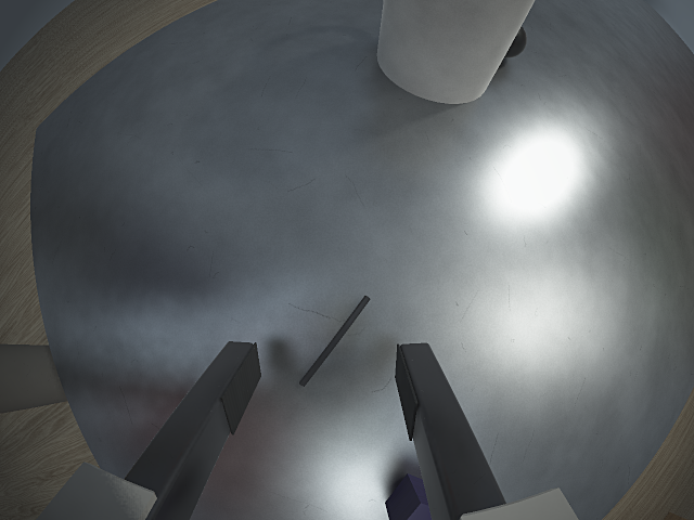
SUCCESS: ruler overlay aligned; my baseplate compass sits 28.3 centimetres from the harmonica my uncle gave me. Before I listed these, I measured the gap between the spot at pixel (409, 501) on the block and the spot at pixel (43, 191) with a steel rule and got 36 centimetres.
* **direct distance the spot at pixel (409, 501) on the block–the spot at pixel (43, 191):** 36 centimetres
